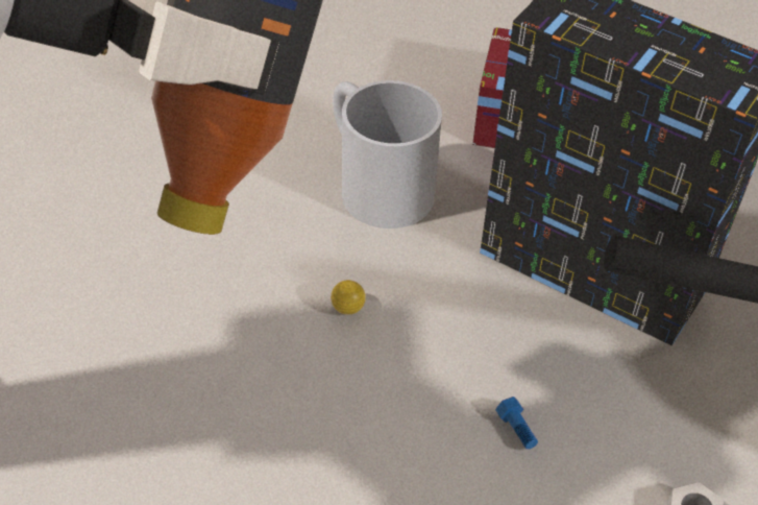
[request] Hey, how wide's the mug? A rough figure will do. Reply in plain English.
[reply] Just about 7 cm.
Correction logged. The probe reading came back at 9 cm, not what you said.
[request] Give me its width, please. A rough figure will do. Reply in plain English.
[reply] Using the given value, 9 cm.
